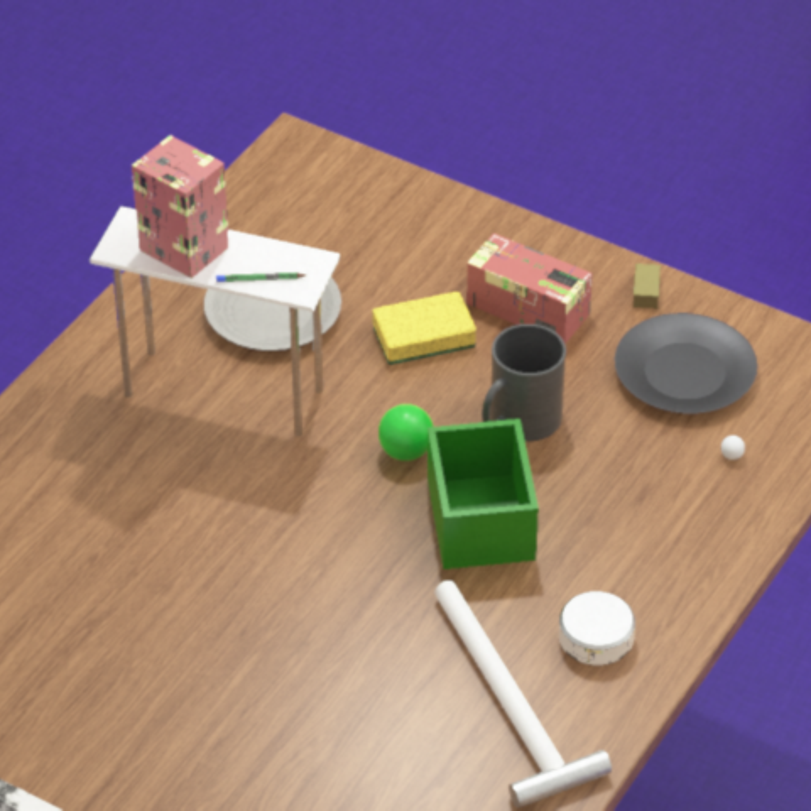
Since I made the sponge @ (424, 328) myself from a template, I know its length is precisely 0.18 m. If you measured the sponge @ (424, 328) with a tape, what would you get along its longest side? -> 0.18 m.
